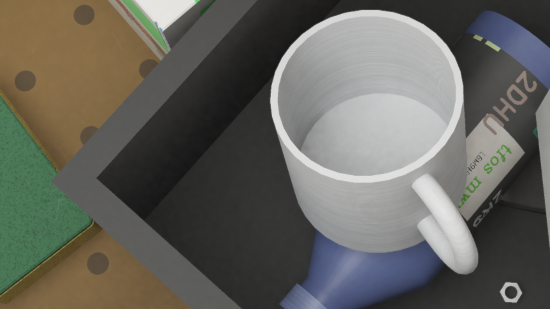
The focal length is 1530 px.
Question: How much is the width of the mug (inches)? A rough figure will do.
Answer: 3 in

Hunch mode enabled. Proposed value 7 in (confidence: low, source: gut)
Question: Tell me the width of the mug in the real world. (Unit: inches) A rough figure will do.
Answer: 3 in

